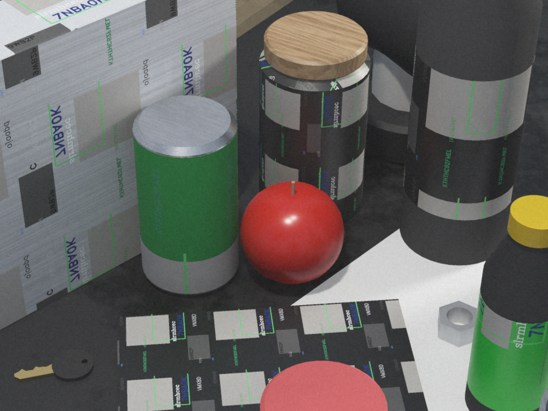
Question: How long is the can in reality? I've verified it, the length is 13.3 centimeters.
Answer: 13.3 centimeters

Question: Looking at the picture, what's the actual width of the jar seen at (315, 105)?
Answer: approx. 7.4 centimeters

